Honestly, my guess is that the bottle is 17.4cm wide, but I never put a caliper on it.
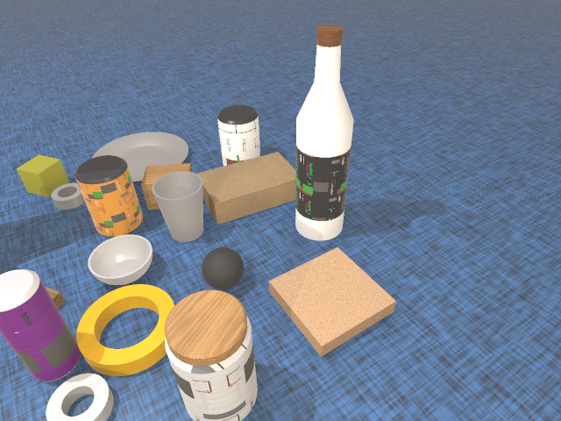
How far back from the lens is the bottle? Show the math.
True span ~ 7.2 cm
Opposite edges: (296, 132), (351, 133)
Apparent span = sqrt((351 - 296)**2 + (133 - 132)**2) = 55 px
Focal length ~ 410 px
Depth = focal length * true span / apparent span = 410 * 7.2 / 55 = 53.7 cm
